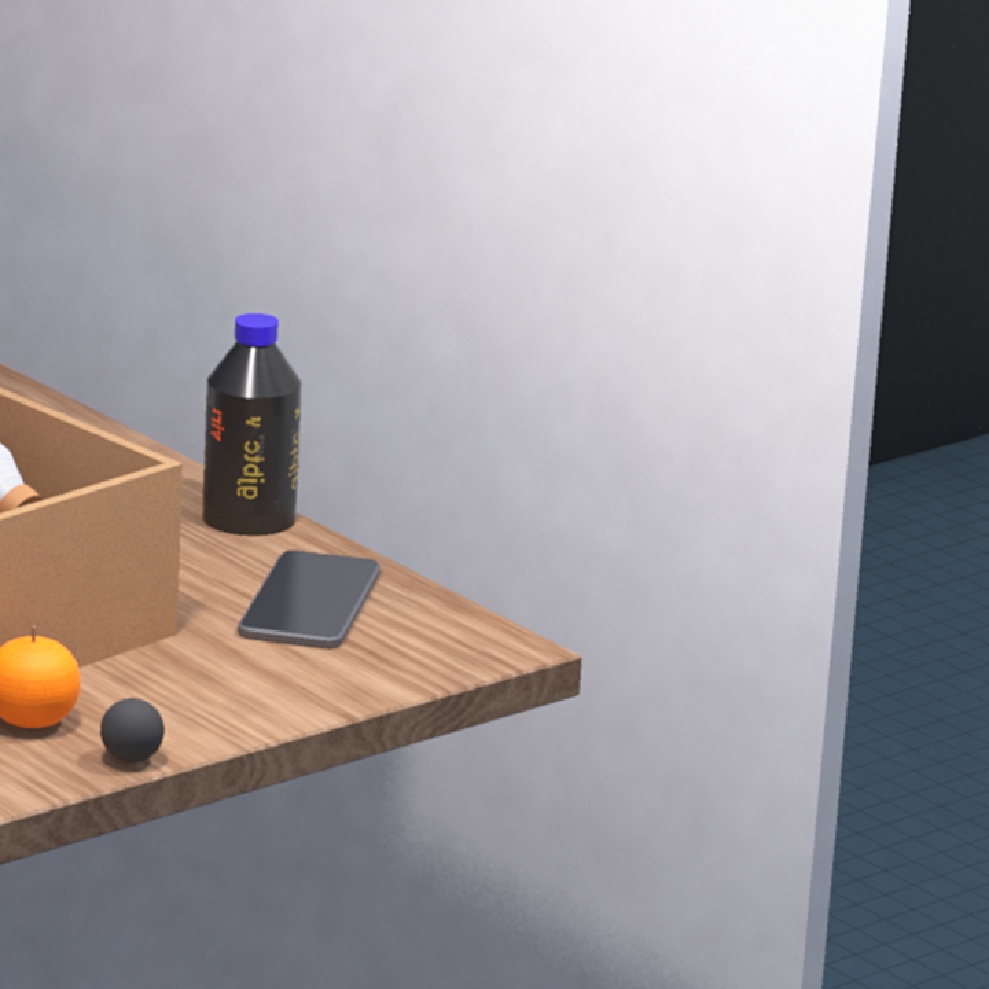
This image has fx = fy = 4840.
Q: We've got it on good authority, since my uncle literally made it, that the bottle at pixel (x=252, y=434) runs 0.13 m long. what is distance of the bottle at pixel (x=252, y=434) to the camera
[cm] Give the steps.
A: Real span = 13.0 cm (as stated)
Edges: (248, 535), (256, 314)
Apparent span = √((256 − 248)² + (535 − 314)²) = 221 px
Distance = focal length × real span ÷ apparent span = 4840 × 13.0 ÷ 221 = 284.7 cm
